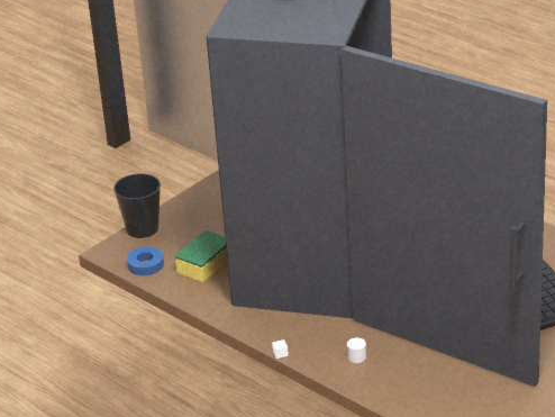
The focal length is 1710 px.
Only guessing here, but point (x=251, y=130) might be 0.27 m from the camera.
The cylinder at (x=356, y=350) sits 2.96 m from the camera.
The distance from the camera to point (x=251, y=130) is 2.91 m.
